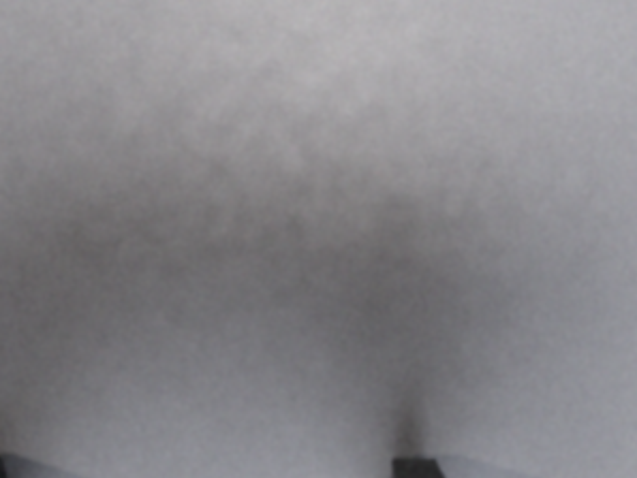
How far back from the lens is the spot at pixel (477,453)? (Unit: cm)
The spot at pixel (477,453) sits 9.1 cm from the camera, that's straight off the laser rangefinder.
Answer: 9.1
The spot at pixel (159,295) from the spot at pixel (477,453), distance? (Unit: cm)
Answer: 3.8
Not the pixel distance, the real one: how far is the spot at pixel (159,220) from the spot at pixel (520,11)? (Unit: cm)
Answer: 3.6
